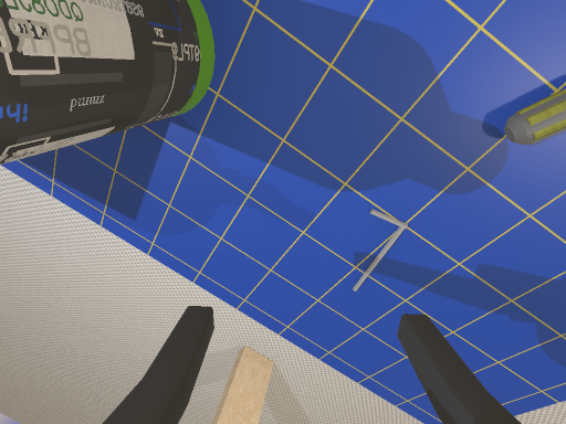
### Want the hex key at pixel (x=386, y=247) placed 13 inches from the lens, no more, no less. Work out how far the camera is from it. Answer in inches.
I'd say 6.2 inches.

